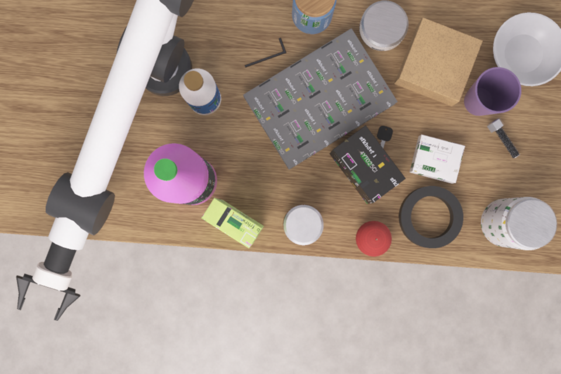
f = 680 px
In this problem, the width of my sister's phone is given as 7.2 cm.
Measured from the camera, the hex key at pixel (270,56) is 124.6 cm away.
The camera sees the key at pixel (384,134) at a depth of 124.2 cm.
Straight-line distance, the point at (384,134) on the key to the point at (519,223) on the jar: 28.7 cm.
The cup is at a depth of 123.2 cm.
